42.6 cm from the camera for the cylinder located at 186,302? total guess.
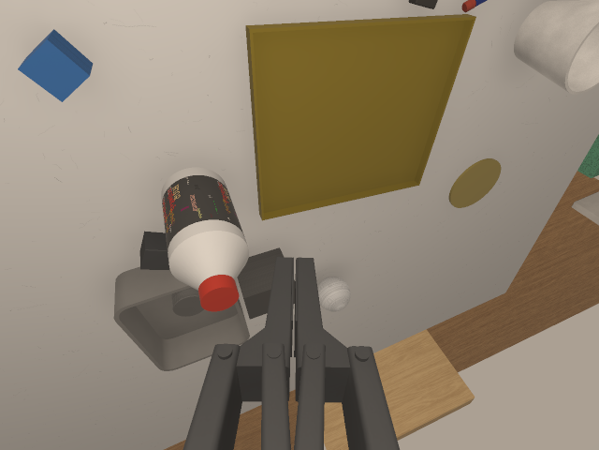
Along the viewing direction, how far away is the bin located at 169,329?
48.7 cm

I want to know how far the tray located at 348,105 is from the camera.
34.8 cm

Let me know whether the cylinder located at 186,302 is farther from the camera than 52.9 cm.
no

